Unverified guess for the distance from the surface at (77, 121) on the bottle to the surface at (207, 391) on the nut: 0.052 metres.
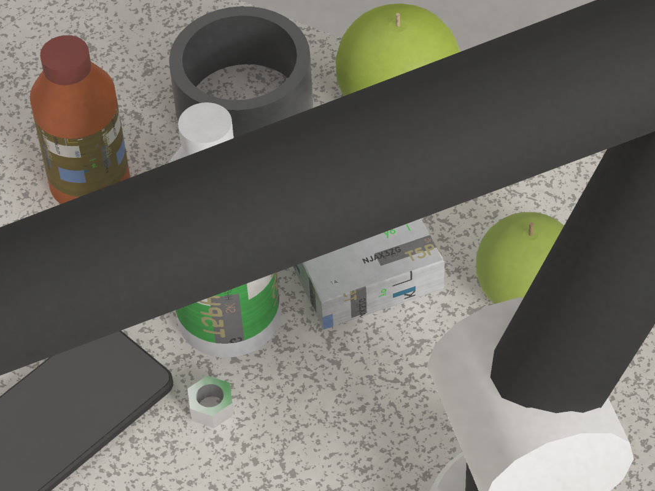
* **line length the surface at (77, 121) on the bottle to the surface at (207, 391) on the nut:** 0.187 metres
